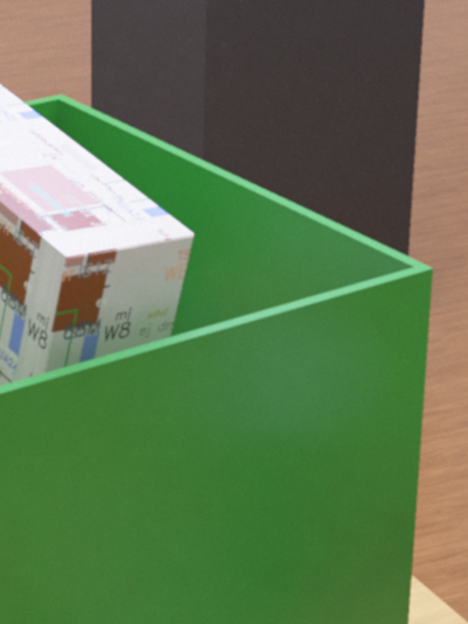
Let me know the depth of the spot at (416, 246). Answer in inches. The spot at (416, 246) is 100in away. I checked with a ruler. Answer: I'll go with the given 100in.
